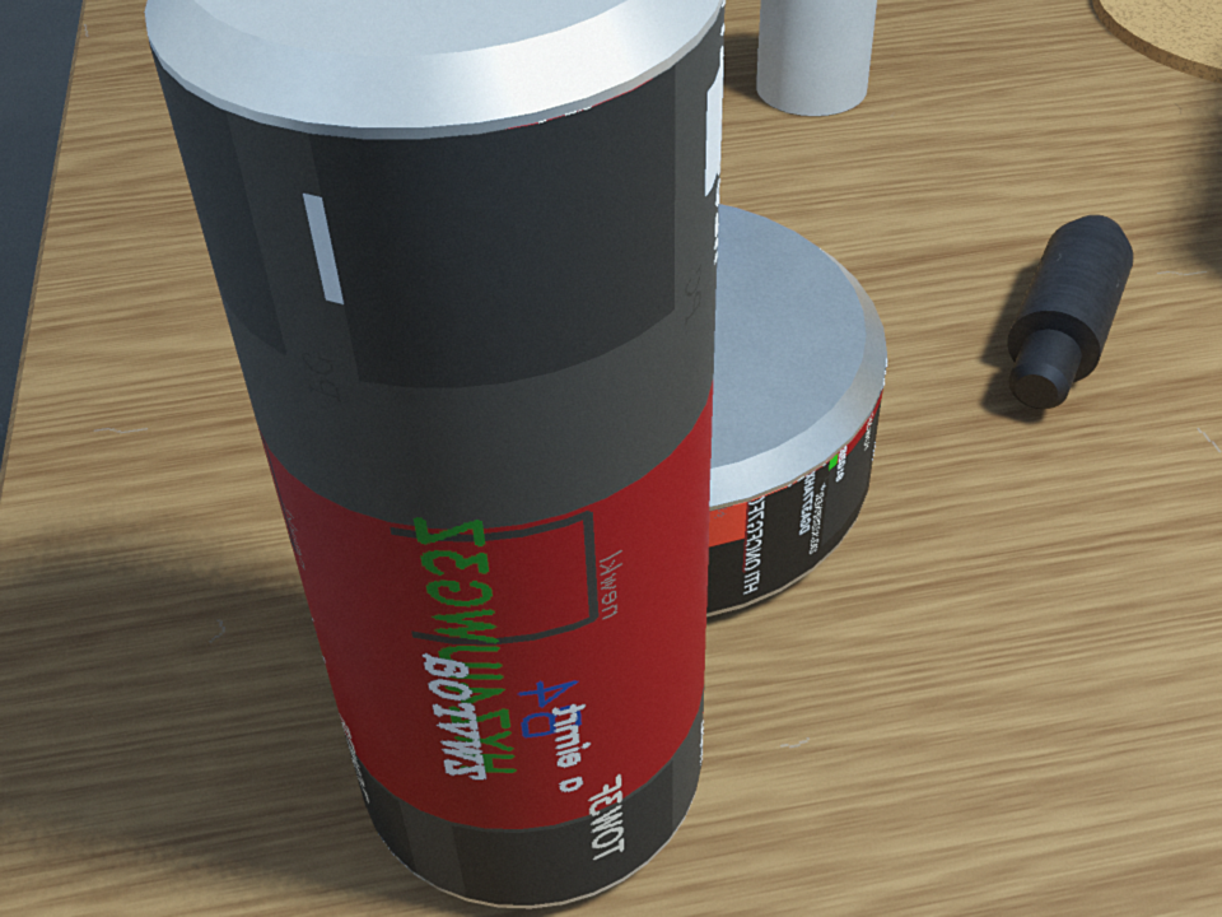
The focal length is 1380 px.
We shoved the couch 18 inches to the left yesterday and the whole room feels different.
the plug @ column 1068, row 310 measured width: 0.7 inches
